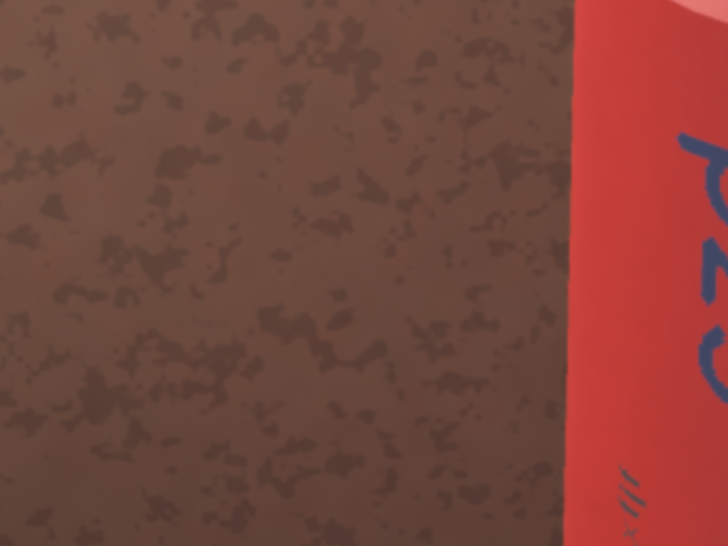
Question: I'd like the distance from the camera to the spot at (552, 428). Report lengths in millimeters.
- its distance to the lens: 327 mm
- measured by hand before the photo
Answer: Based on your figure, 327 mm.

